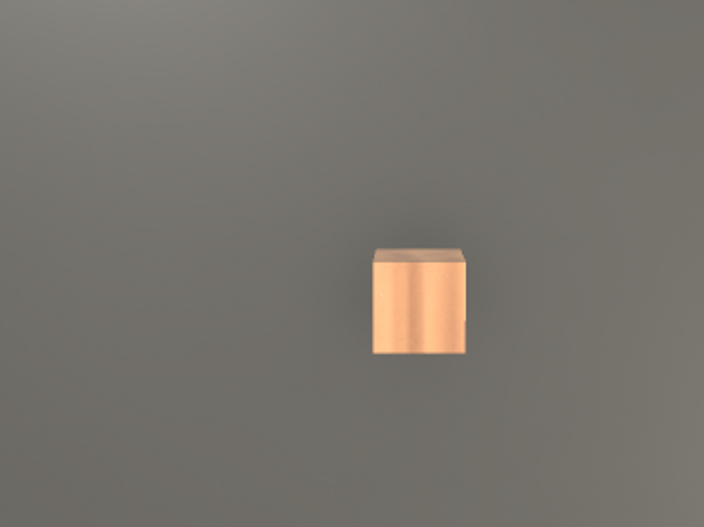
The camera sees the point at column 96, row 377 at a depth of 179 millimeters.
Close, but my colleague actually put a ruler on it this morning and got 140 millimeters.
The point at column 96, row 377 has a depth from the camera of 140 millimeters.
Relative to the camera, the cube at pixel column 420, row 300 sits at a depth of 121 millimeters.
